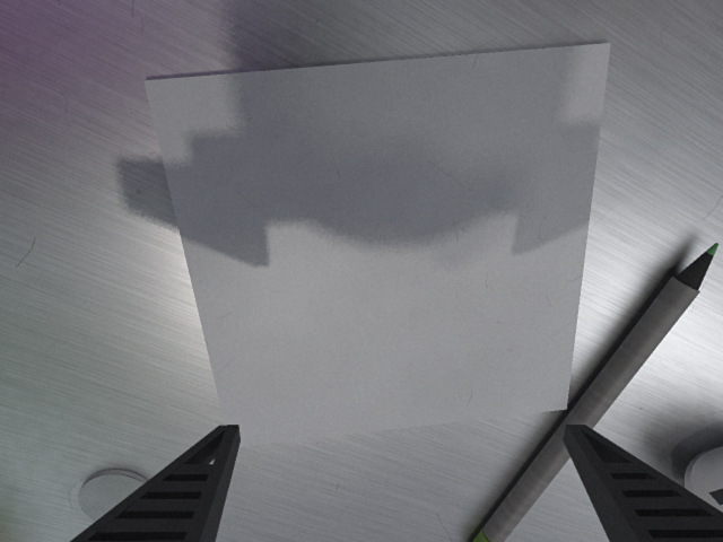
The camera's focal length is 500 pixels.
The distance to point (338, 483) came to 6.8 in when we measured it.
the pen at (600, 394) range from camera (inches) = 6.2
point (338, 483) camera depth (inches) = 6.8
